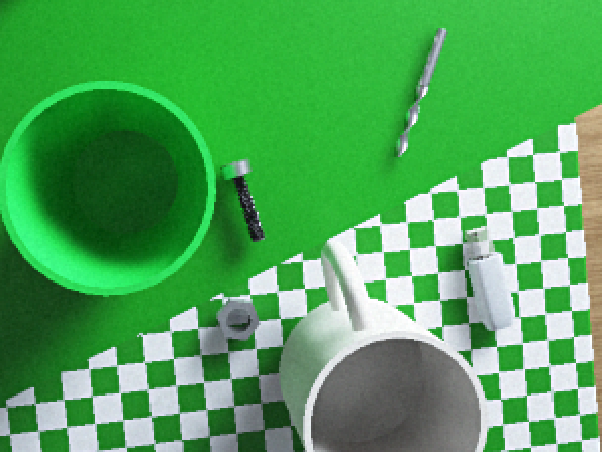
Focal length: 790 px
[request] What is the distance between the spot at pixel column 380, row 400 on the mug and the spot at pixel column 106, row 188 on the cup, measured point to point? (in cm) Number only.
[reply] 18.1
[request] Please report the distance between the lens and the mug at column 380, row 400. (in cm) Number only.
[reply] 42
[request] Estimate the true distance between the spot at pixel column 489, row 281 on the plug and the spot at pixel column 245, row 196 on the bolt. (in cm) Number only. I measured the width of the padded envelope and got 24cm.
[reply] 13.4
